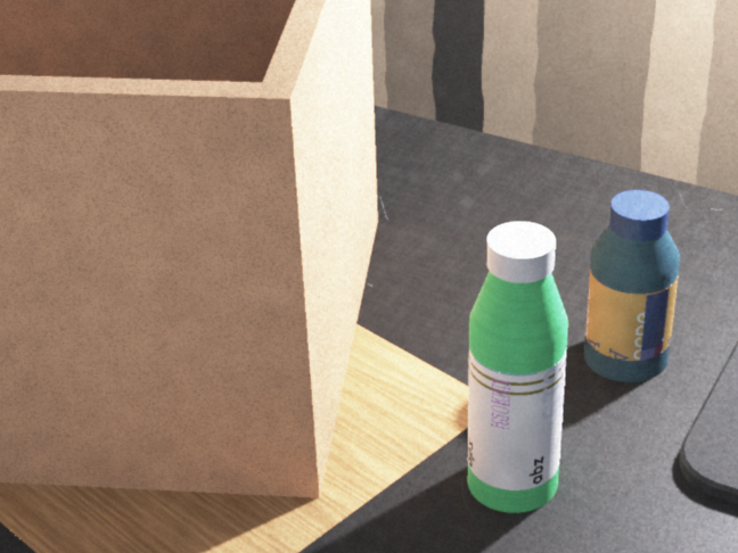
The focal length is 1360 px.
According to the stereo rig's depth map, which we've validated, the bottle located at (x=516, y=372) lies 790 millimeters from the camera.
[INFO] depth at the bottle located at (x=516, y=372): 790 millimeters.
